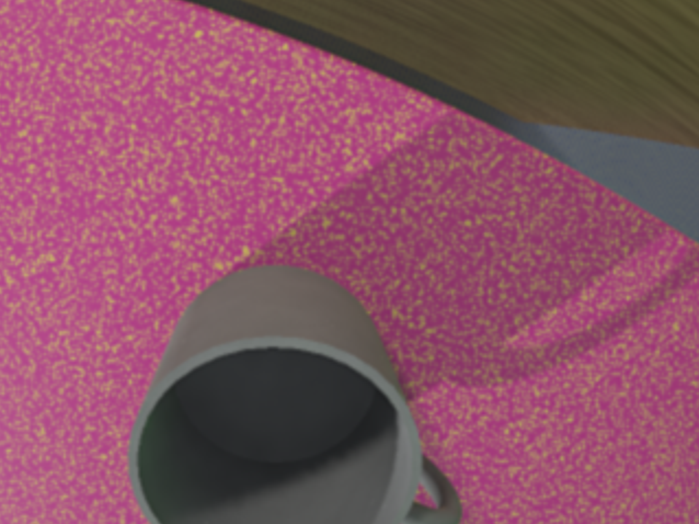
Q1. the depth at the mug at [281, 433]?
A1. approximately 10.2 inches

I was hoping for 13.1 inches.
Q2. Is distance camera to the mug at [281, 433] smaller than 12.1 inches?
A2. yes

